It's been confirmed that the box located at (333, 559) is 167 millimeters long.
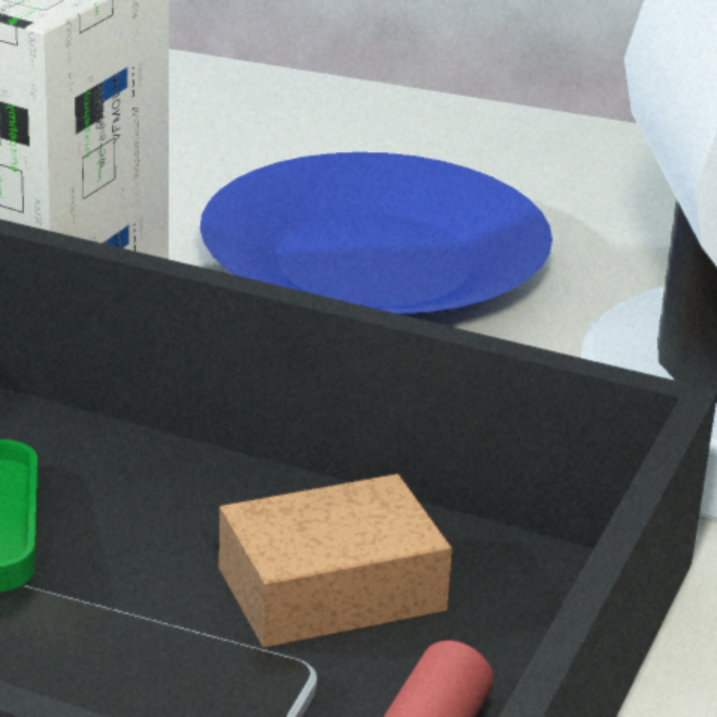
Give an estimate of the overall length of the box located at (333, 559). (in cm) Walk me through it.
Actual span: about 16.7 cm (your figure)
So the length is 16.7 cm.
